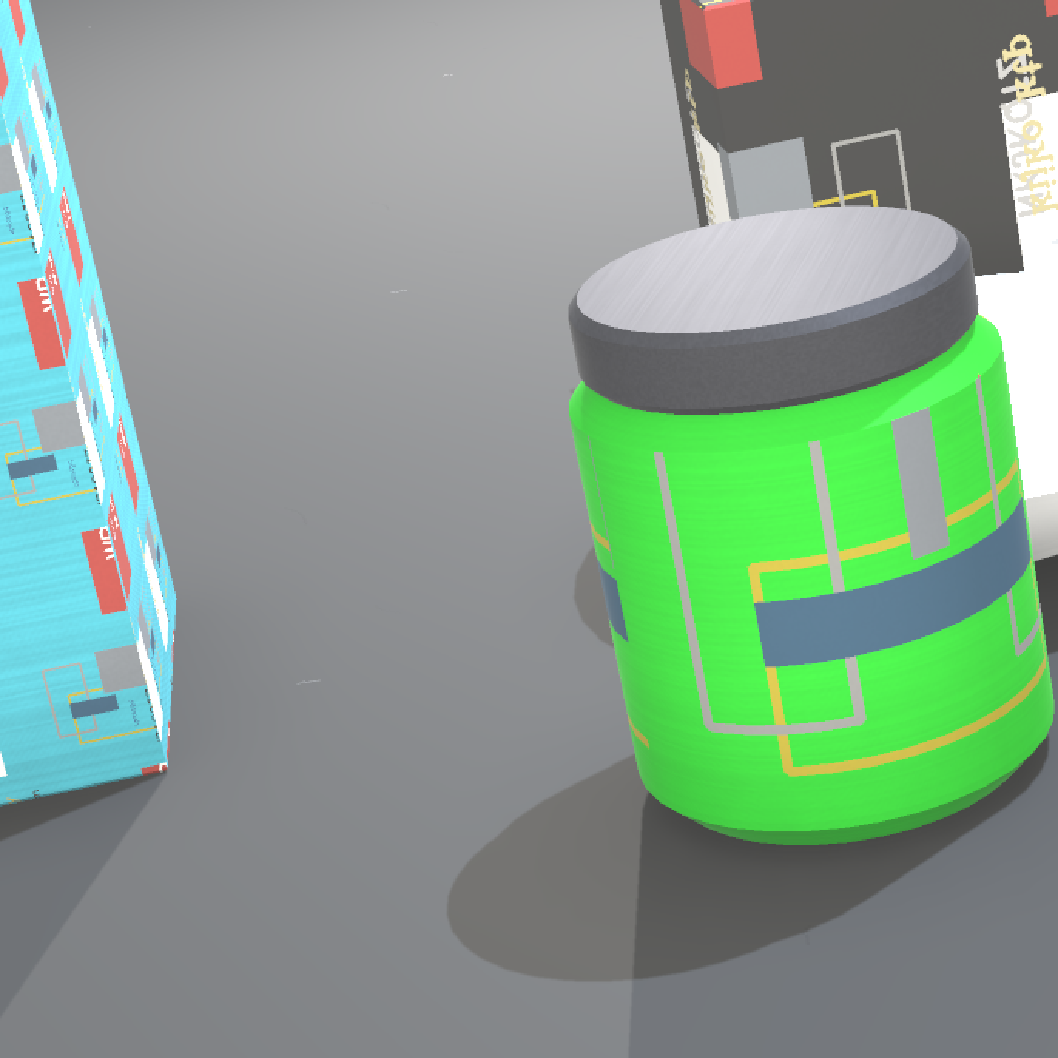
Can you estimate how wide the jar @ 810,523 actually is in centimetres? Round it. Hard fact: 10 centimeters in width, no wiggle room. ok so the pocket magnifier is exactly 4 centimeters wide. The stated value is 10 centimeters.
